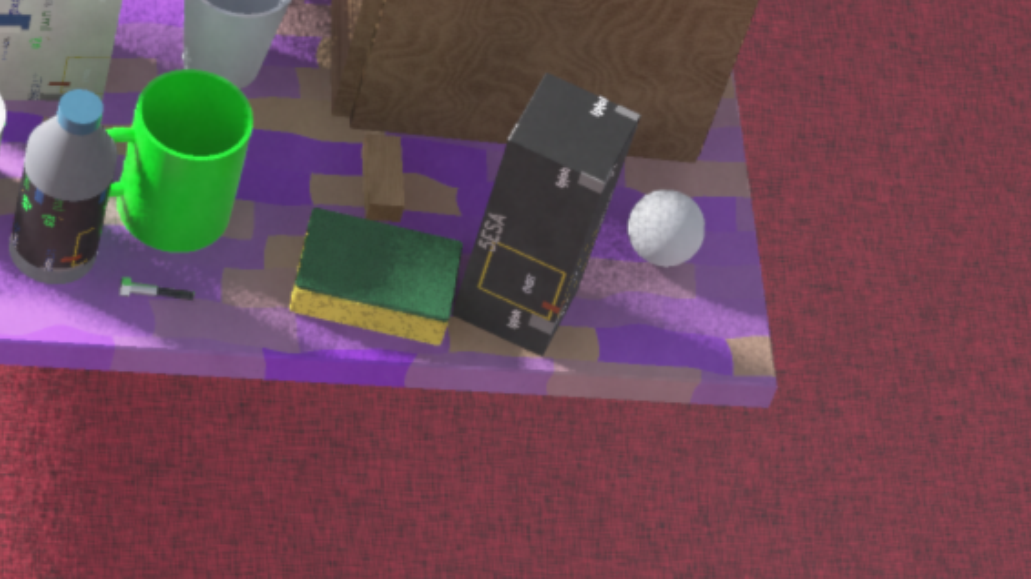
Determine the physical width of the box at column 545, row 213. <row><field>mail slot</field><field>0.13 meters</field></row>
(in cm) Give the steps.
Depth ≈ 275.7 cm
Endpoints: (490, 195), (598, 234)
Apparent size = √((598 − 490)² + (234 − 195)²) = 115 px
Focal length ≈ 3950 px
True size = depth × apparent size / focal length = 275.7 × 115 / 3950 = 8.0 cm
